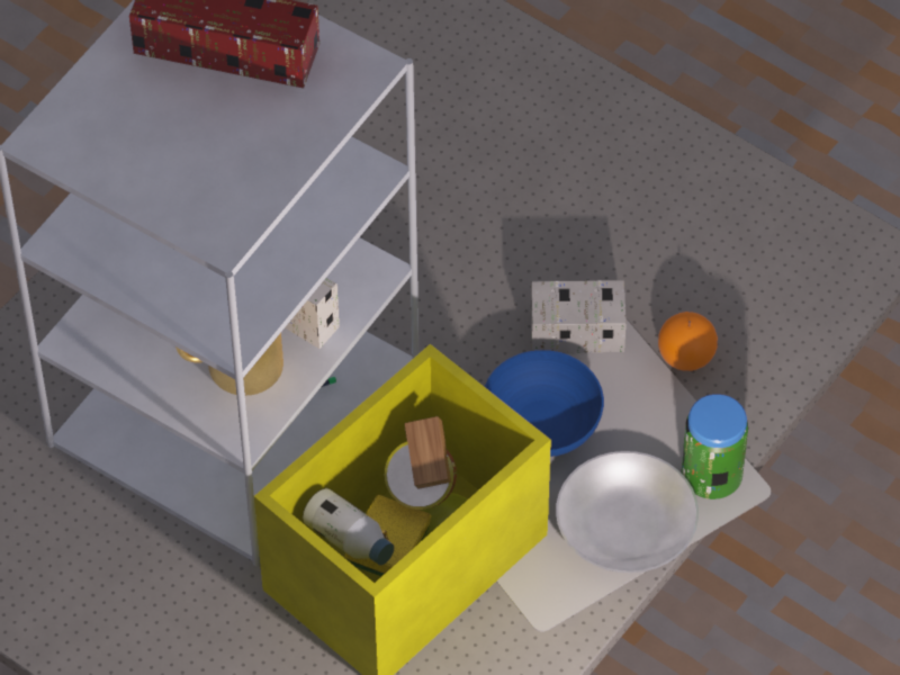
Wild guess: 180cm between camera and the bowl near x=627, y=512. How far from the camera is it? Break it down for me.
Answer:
Real span ≈ 17.6 cm
Endpoints: (556, 511), (698, 511)
Apparent span = 698 − 556 = 142 px
Focal length ≈ 3670 px
Depth = focal length × real span ÷ apparent span = 3670 × 17.6 ÷ 142 = 454.9 cm
